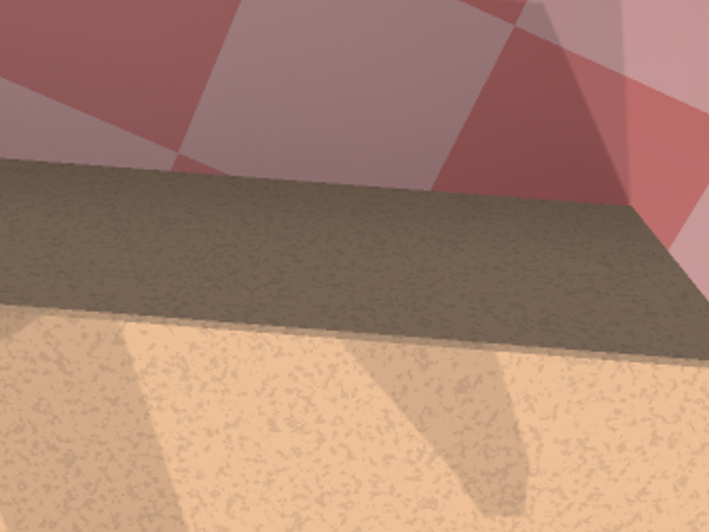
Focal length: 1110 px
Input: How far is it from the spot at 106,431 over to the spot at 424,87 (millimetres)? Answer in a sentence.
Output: A string stretched from the spot at 106,431 to the spot at 424,87 would measure 94 mm.
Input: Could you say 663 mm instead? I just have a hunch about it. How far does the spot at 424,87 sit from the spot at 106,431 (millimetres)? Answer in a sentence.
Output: The straight-line distance between the spot at 106,431 and the spot at 424,87 is 94 mm.
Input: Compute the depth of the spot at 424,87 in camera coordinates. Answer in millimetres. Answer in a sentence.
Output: The camera sees the spot at 424,87 at a depth of 215 mm.
